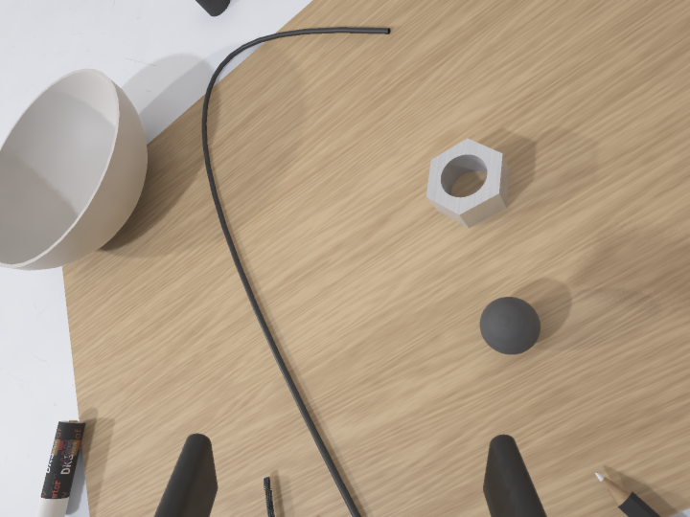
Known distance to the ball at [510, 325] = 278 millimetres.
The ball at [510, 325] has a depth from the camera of 278 millimetres.
